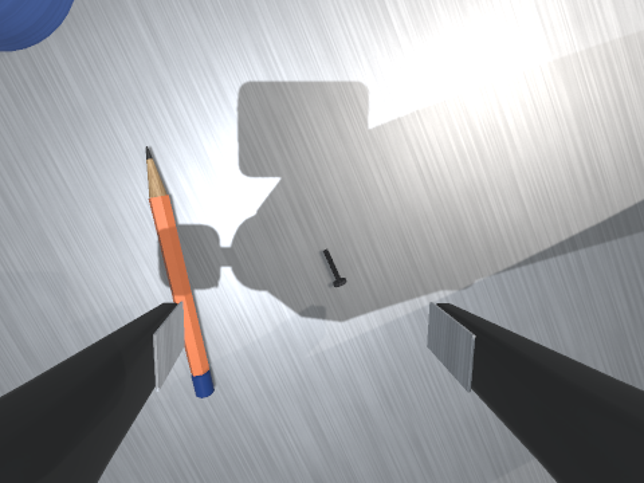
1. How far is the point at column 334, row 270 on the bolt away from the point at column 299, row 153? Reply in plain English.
Around 2.5 inches.
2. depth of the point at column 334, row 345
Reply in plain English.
Estimated at 8.4 inches.
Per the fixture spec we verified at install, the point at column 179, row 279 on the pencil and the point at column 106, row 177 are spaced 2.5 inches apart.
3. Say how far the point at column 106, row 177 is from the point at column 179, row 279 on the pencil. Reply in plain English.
I get 2.5 inches.
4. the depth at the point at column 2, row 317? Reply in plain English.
The camera is 7.5 inches from the point at column 2, row 317.
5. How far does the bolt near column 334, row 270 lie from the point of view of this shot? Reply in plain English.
It's 7.9 inches away.
